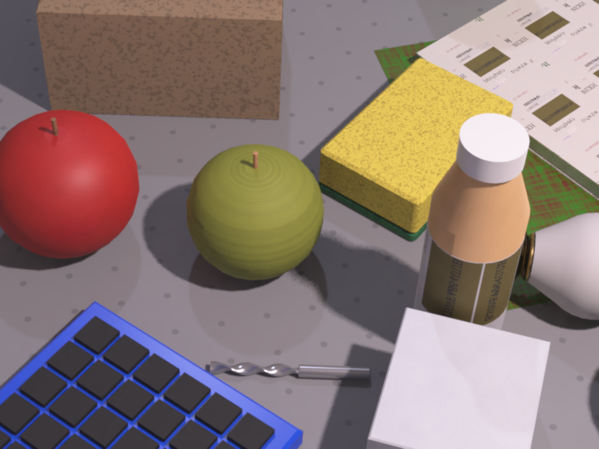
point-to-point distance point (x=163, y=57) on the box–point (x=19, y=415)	230 mm
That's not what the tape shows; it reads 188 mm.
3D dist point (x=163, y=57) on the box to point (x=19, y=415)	188 mm
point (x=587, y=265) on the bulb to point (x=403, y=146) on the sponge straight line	104 mm
